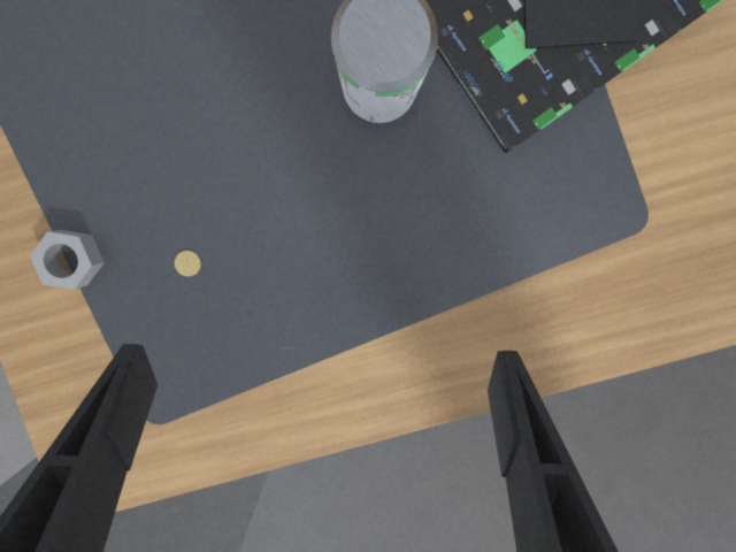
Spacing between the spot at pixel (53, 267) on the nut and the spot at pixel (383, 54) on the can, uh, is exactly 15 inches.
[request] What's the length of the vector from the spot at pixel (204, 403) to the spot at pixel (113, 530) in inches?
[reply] 55.1 inches
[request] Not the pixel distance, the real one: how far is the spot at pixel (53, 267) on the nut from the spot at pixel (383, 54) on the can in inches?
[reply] 15 inches
